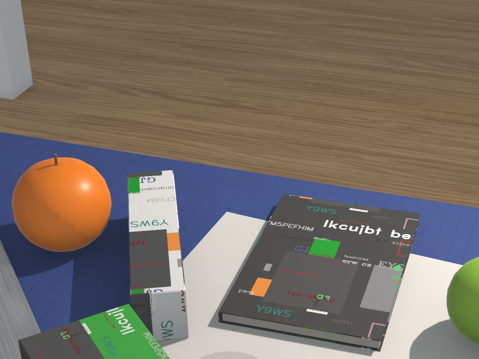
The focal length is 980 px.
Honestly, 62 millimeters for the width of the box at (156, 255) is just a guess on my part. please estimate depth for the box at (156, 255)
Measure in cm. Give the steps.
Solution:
Actual size ≈ 4.0 cm
Endpoints: (129, 257), (181, 254)
Size in pixels = √((181 − 129)² + (257 − 254)²) = 52 px
Distance = focal length × actual size / size in pixels = 980 × 4.0 / 52 = 75.4 cm
